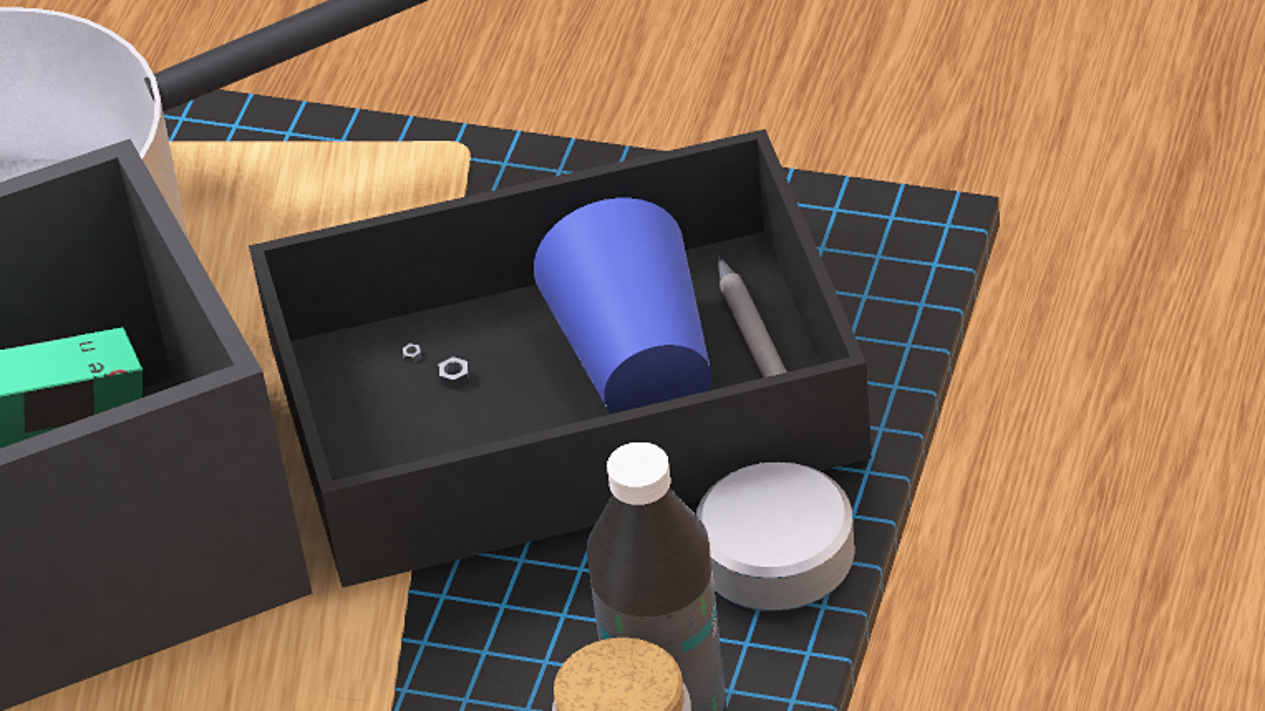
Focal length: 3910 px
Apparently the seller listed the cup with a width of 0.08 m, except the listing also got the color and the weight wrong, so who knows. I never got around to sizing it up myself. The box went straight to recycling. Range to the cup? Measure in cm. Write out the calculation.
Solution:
Real size ~ 7.7 cm
Edge pixels: (556, 319), (692, 287)
Size in pixels = sqrt((692 - 556)**2 + (319 - 287)**2) = 140 px
Distance from the camera = focal length * real size / size in pixels = 3910 * 7.7 / 140 = 215.1 cm
